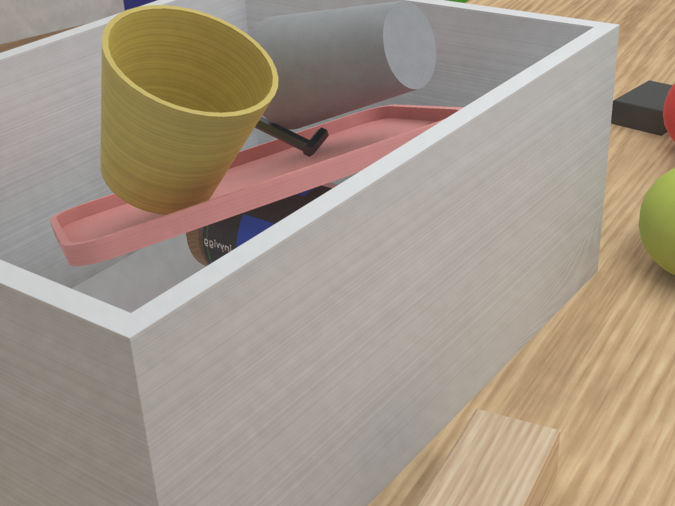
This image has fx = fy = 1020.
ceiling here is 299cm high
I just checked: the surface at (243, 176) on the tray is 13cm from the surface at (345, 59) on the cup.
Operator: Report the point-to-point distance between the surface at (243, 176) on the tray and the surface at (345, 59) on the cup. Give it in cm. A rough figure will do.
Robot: 13
